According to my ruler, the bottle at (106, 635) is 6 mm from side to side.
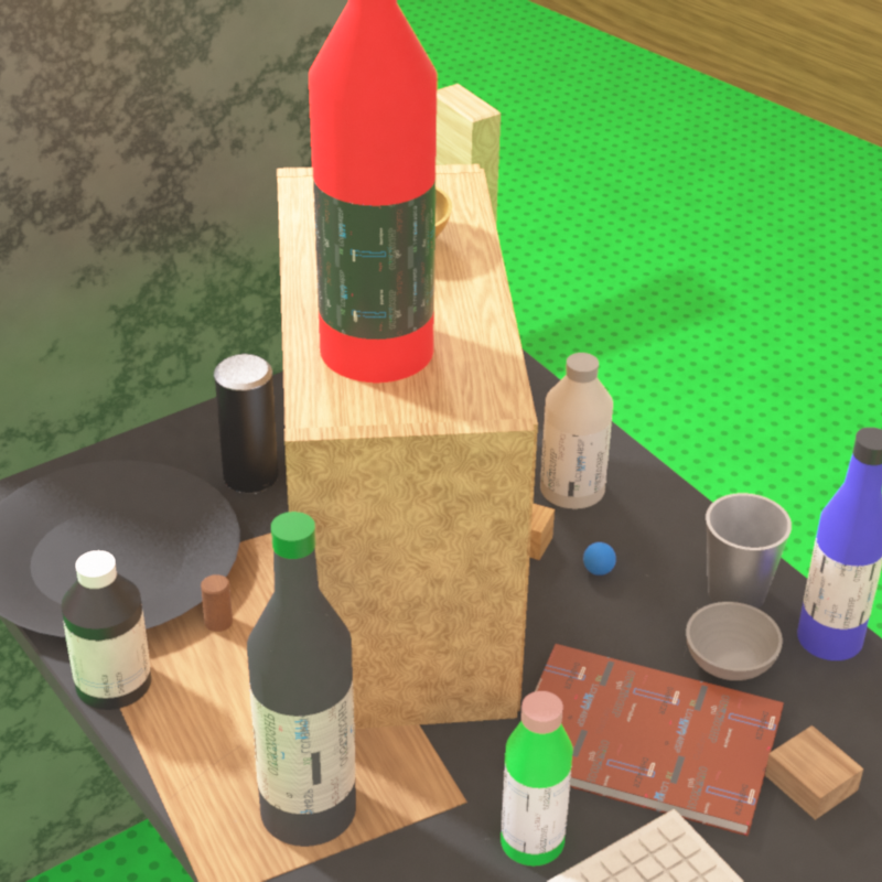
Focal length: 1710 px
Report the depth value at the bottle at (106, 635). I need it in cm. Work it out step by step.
6 mm can't be right, so I'll go by the picture.
Physical span: about 6.1 cm
Edges: (66, 635), (144, 624)
Span in the image = sqrt((144 - 66)^2 + (635 - 624)^2) = 79 px
Depth = focal length * physical span / span in the image = 1710 * 6.1 / 79 = 132.0 cm
